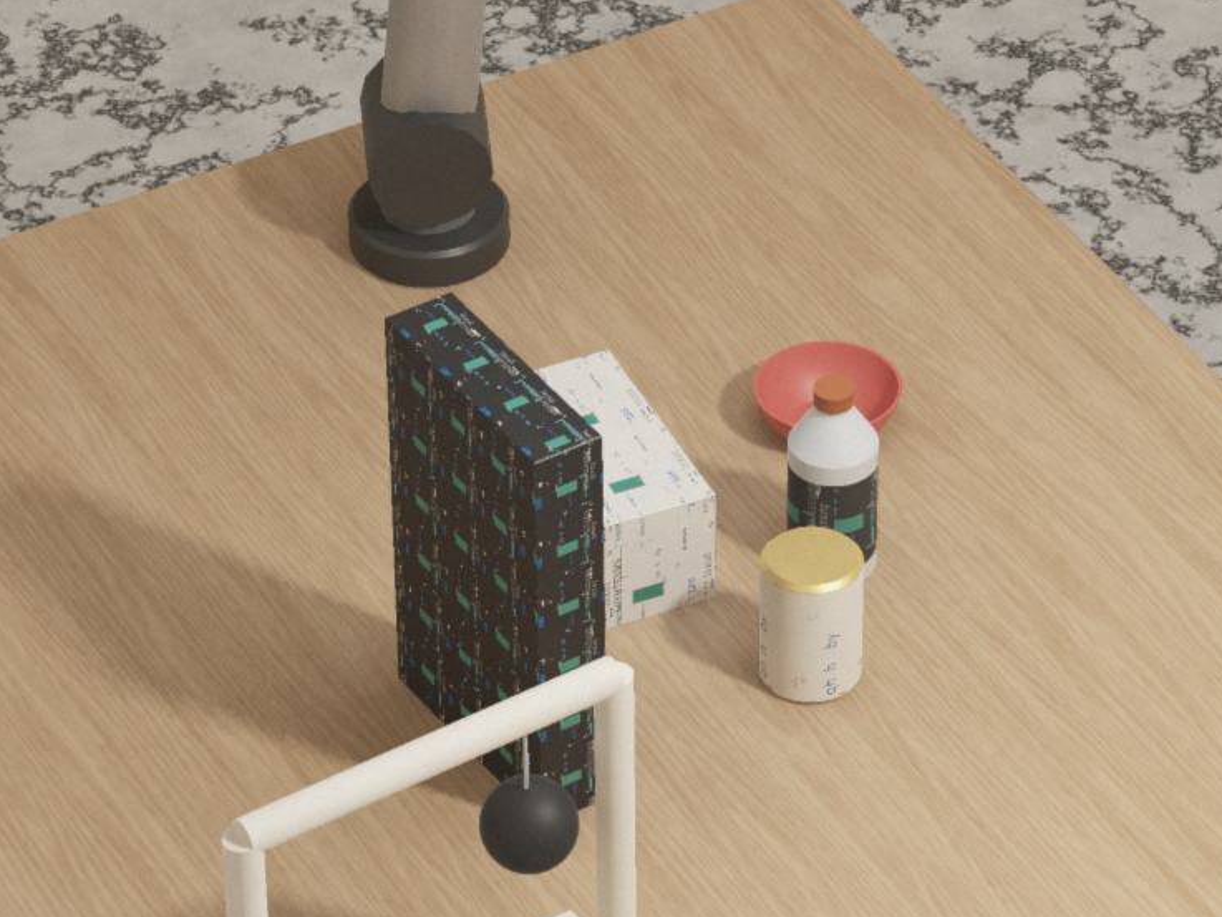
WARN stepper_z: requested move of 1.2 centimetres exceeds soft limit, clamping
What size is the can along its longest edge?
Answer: roughly 13 centimetres
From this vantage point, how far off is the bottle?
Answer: roughly 490 centimetres
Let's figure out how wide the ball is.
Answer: roughly 6 centimetres
